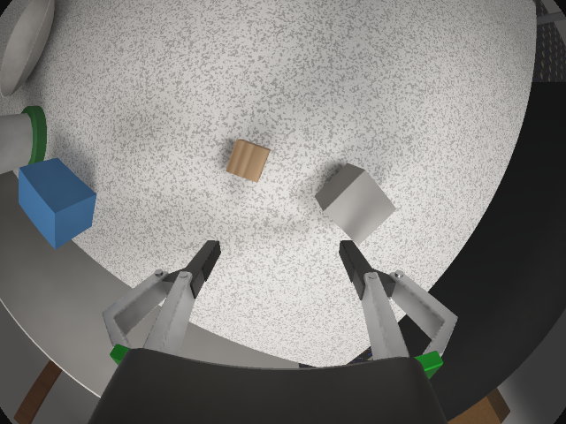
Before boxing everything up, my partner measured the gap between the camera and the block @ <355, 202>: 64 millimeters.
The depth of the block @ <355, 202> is 64 millimeters.
